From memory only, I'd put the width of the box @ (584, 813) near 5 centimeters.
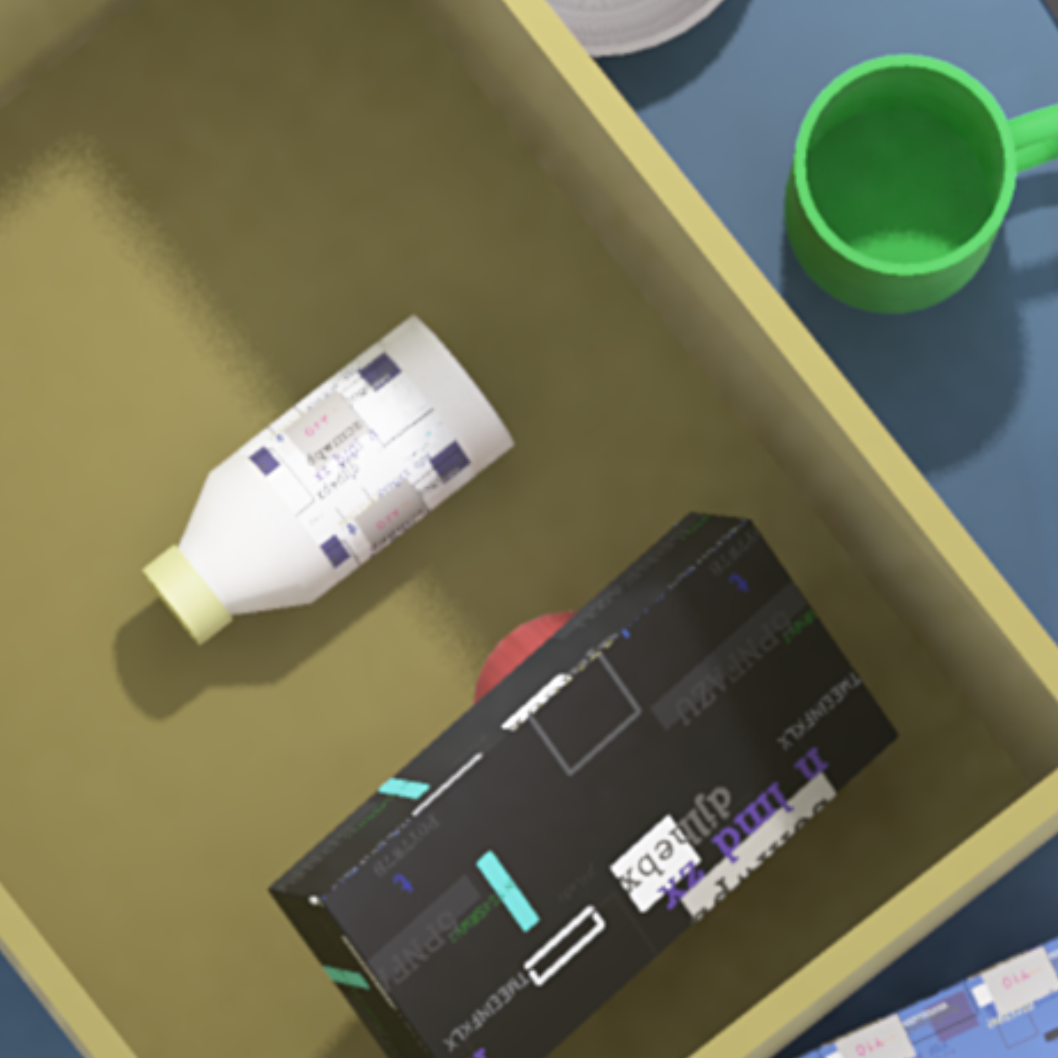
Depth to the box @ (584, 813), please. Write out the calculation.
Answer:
True size ~ 9.5 cm
Edges: (482, 696), (687, 925)
Size in pixels = sqrt((687 - 482)**2 + (925 - 696)**2) = 307 px
Focal length ~ 10130 px
Depth = focal length * true size / size in pixels = 10130 * 9.5 / 307 = 313.5 cm
